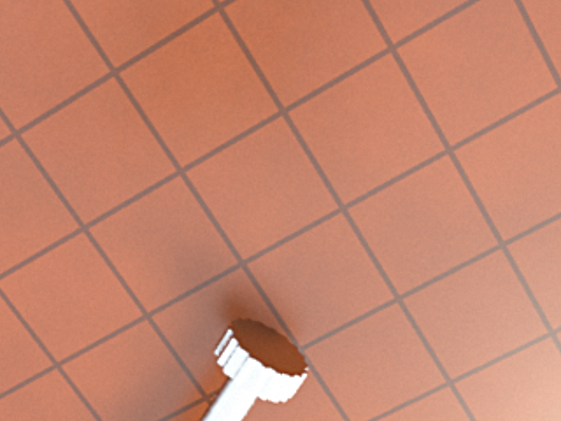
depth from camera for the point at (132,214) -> 20.9 cm.
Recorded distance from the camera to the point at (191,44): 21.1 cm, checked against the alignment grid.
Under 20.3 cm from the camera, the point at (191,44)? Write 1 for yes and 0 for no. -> 0
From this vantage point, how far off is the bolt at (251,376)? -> 21.9 cm.
